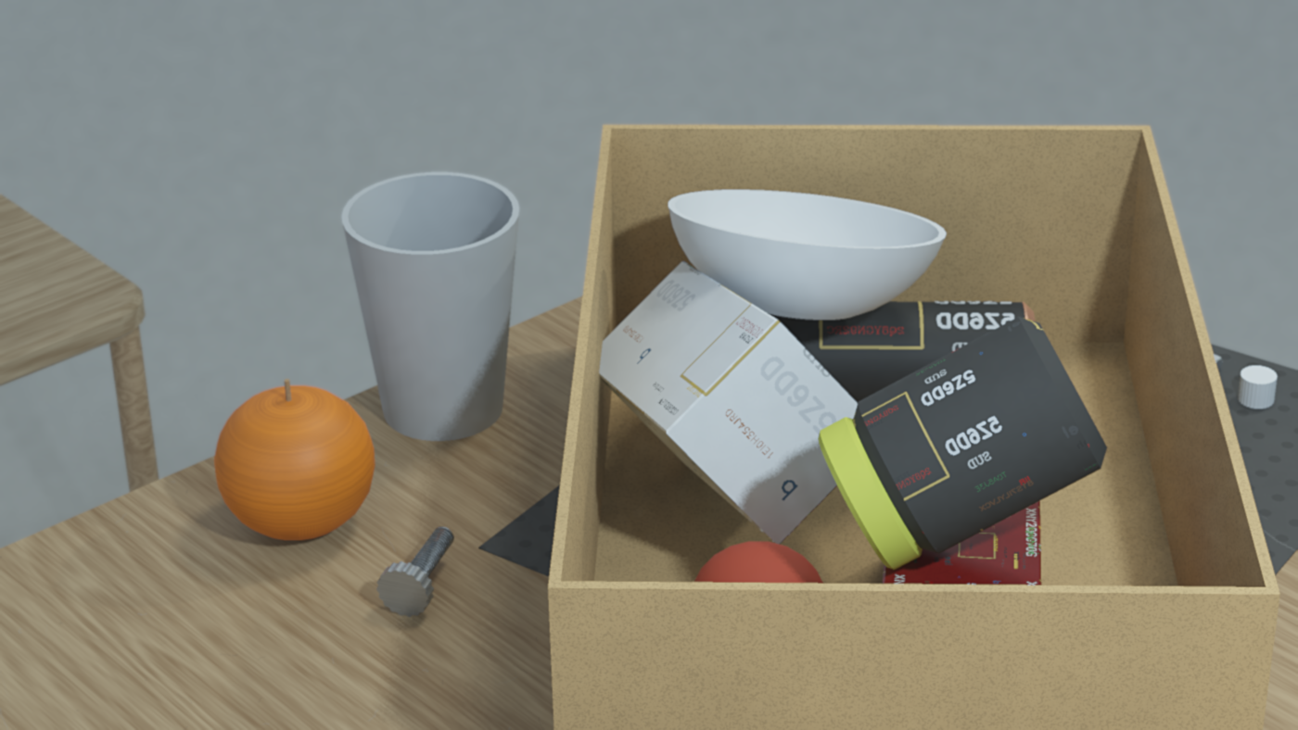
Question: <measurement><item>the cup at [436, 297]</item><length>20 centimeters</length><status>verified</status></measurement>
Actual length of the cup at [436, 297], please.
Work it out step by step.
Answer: Real span ≈ 20.0 cm (from the question)
No estimate is needed, so the answer is 20.0 cm.
